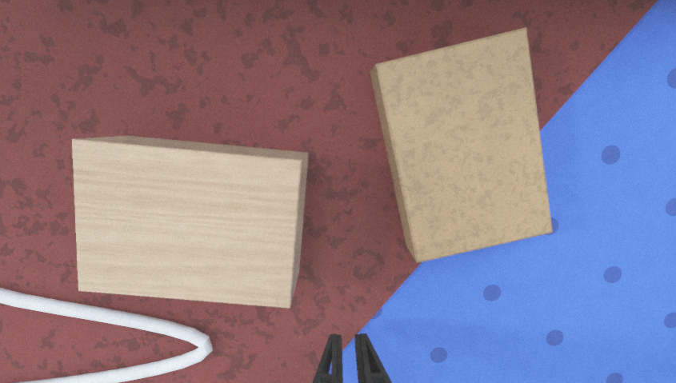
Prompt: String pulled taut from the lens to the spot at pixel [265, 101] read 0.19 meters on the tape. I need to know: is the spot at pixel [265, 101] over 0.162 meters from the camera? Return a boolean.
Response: True

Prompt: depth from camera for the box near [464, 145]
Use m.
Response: 0.167 meters.

